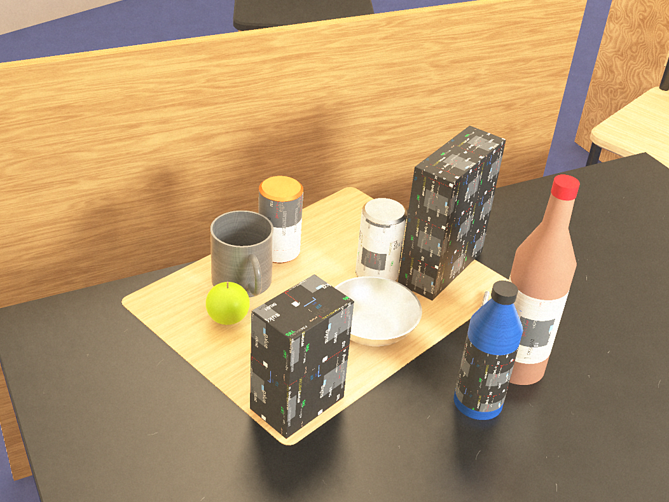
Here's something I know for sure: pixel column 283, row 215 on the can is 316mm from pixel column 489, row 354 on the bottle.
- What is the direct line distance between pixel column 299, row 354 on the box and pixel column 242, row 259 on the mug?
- 218mm
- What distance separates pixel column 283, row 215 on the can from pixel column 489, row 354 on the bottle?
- 316mm
